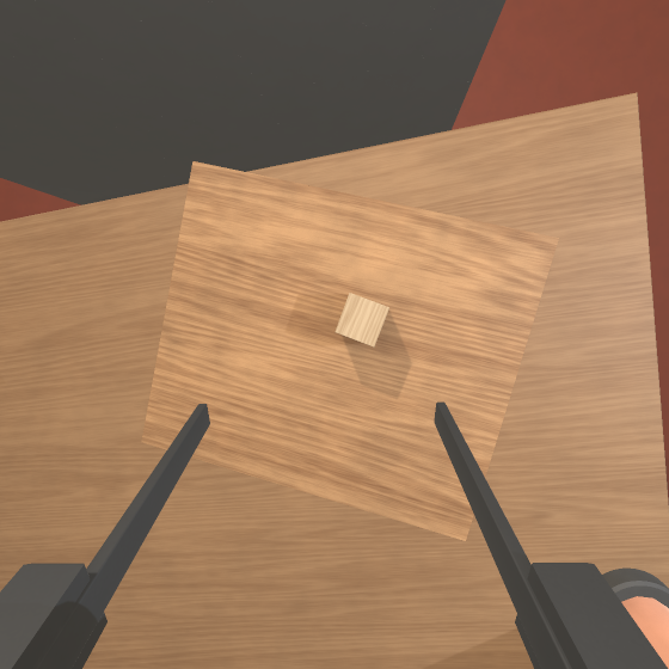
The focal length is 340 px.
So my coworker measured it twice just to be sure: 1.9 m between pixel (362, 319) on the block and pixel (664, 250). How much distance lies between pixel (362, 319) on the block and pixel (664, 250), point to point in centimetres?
190 cm.
